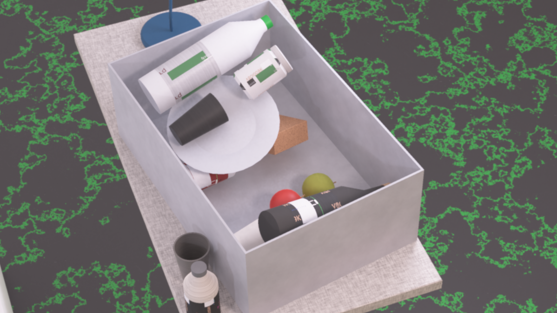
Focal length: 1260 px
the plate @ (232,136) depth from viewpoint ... 8.8 ft
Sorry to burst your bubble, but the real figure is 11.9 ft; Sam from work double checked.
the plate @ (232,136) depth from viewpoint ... 11.9 ft
